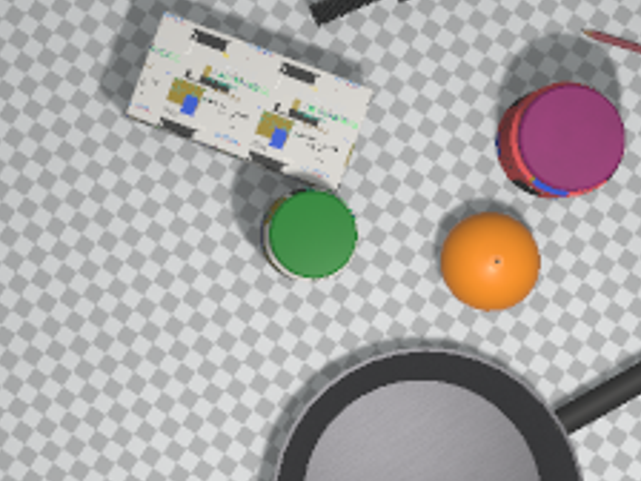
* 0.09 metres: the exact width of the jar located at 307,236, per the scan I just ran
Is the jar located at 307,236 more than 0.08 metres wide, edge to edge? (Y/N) Y
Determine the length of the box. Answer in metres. It's 0.21 metres long.
